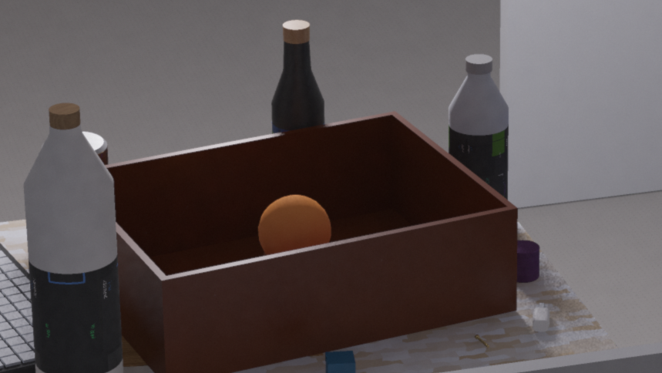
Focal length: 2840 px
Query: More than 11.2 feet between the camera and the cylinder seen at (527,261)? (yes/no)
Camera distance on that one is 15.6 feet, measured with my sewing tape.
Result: yes
